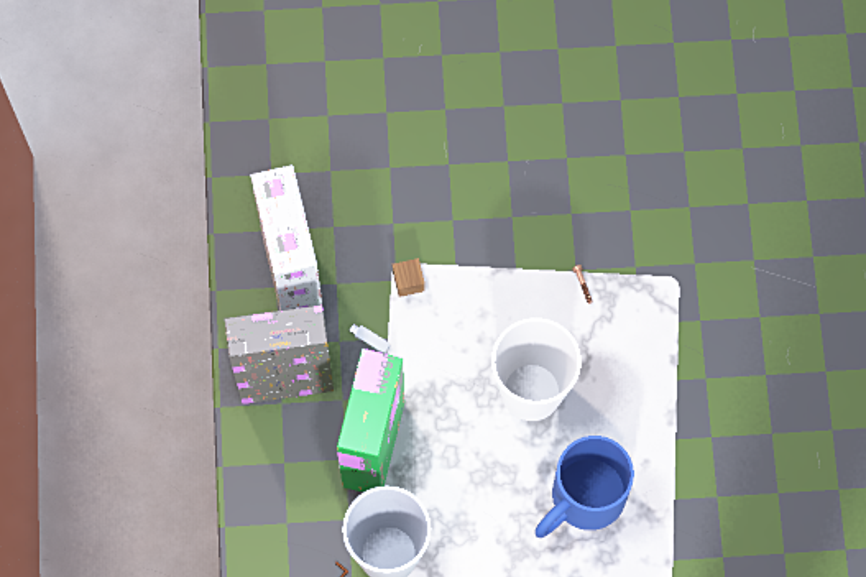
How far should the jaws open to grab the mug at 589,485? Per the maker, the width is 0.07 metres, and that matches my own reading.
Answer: 0.07 metres.
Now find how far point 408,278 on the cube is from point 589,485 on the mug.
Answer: 0.27 metres.
